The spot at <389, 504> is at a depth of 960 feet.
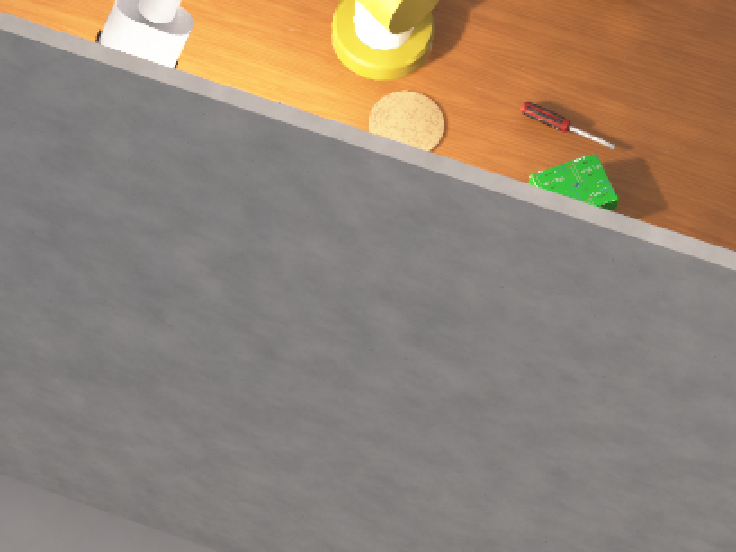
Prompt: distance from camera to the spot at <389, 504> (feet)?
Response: That 960 feet doesn't fit this picture. I'd estimate 10.7 feet.

